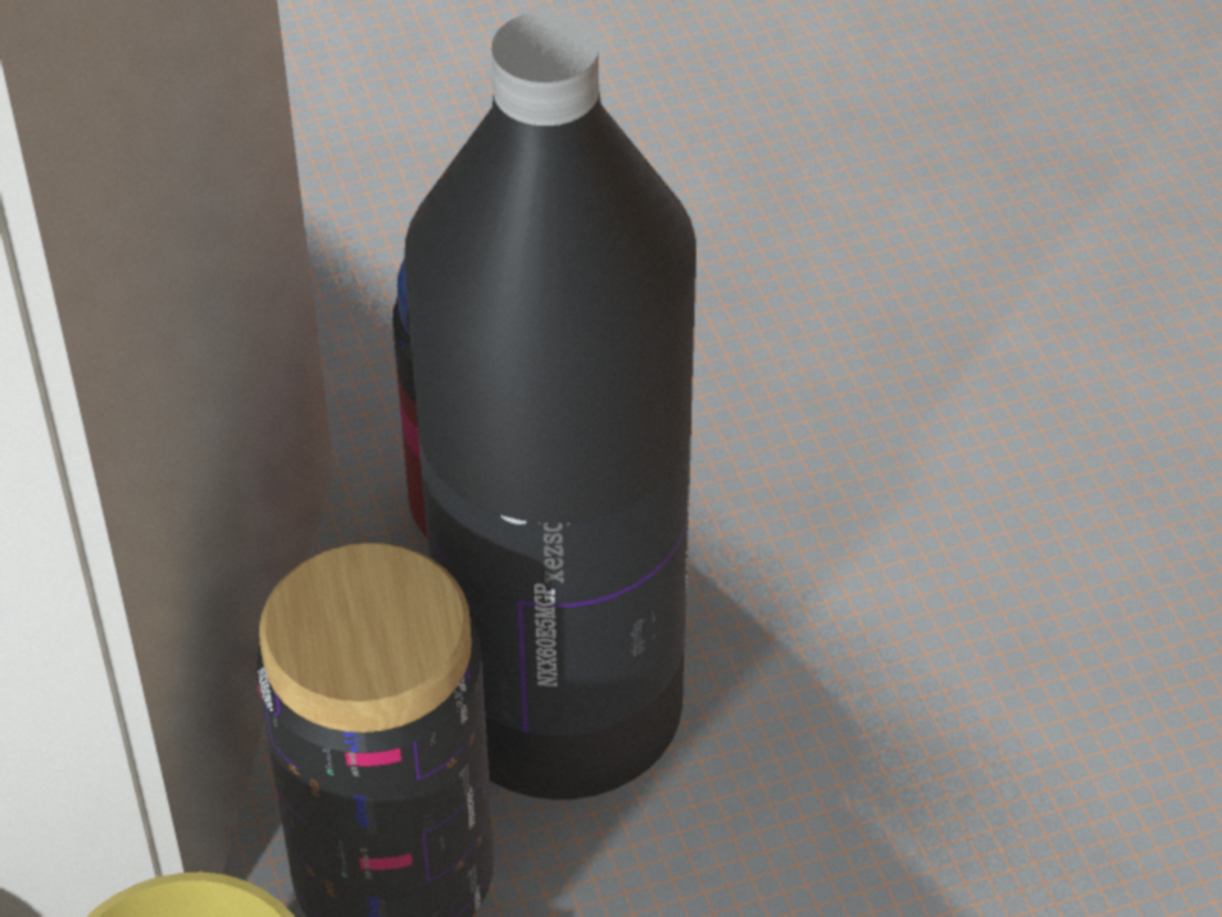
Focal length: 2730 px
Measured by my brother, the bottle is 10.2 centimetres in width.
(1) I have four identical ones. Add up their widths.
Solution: Going by the figure you gave, it's 40.8 centimetres.
